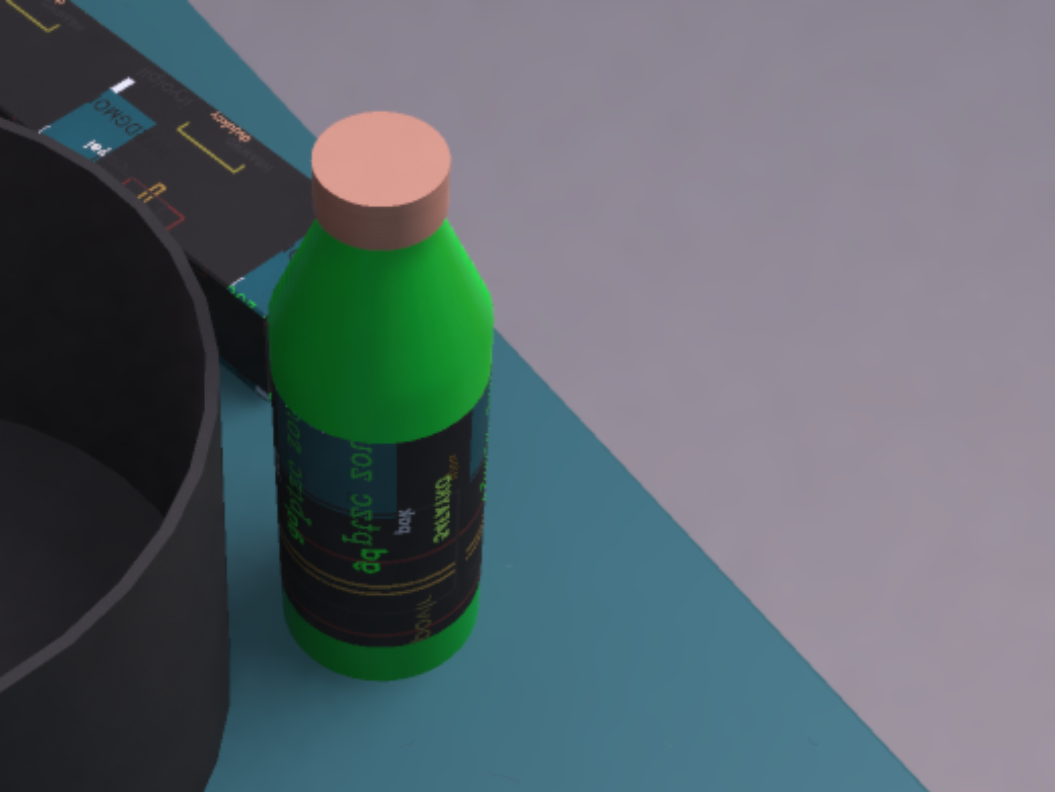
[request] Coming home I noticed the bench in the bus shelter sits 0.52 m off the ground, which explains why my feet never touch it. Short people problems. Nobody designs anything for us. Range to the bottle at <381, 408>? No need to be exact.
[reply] About 0.55 m.
